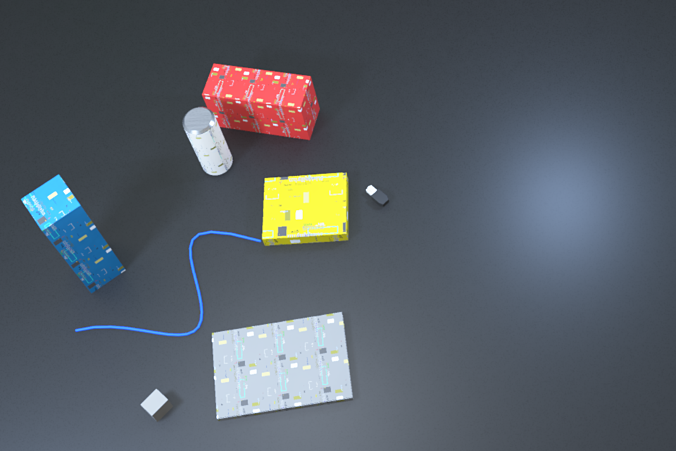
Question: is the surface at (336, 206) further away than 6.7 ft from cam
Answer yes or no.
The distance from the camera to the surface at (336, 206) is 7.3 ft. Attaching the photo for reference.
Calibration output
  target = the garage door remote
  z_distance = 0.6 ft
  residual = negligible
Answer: yes

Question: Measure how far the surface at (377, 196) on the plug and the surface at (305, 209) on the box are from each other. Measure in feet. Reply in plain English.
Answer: It comes to 0.5 ft.

